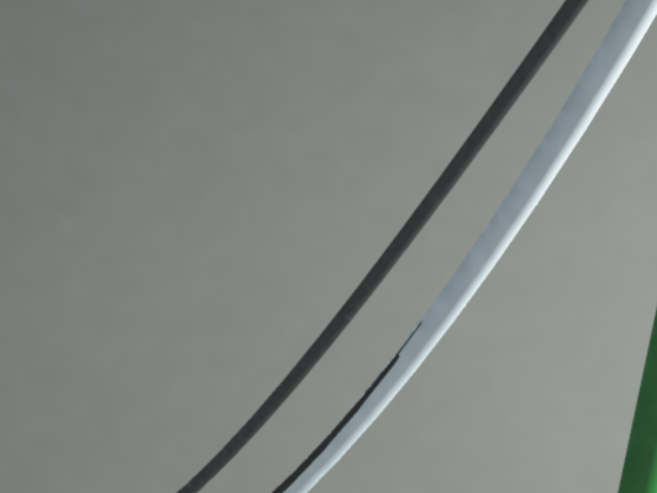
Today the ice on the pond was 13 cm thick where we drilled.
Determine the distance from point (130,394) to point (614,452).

around 24.6 cm

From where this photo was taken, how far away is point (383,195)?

around 76.3 cm

